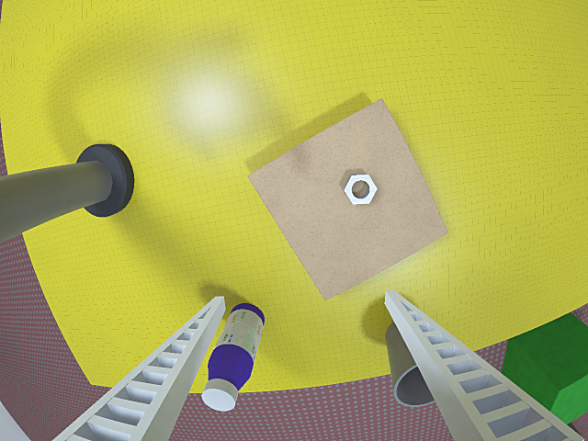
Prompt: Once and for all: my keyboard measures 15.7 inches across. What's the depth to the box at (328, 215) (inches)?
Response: 11 inches

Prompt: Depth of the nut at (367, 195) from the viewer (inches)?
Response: 10.3 inches

